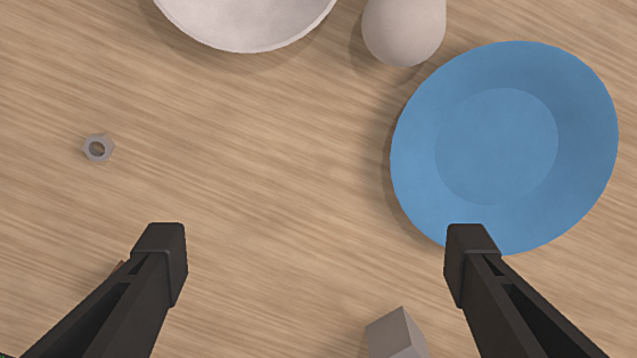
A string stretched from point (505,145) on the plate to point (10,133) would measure 0.379 m.
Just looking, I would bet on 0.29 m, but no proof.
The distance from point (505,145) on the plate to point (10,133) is 0.379 m.
